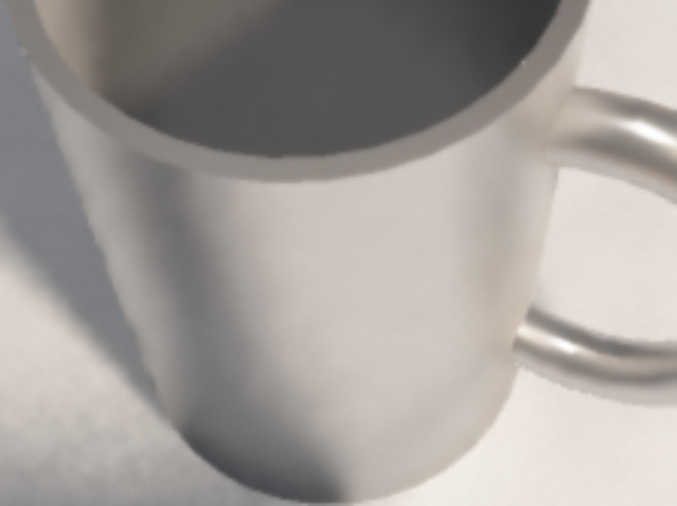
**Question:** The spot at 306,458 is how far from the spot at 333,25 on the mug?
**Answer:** 2.7 inches

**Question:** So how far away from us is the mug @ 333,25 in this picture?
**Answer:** 8.7 inches

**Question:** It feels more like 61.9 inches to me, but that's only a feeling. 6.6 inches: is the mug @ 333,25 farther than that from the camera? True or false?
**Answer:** true

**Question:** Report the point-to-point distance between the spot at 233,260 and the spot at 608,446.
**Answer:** 3.9 inches

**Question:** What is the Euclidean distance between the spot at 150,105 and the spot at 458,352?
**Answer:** 2.5 inches

